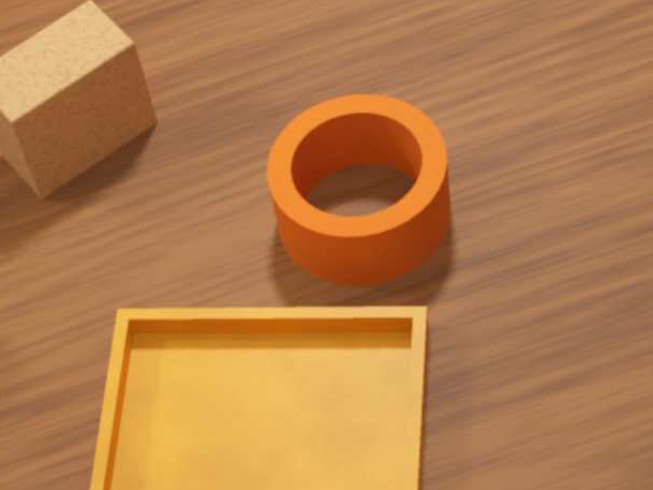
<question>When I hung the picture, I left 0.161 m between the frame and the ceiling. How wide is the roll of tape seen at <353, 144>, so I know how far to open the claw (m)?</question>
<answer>0.1 m</answer>
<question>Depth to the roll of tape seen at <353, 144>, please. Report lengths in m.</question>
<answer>1.075 m</answer>
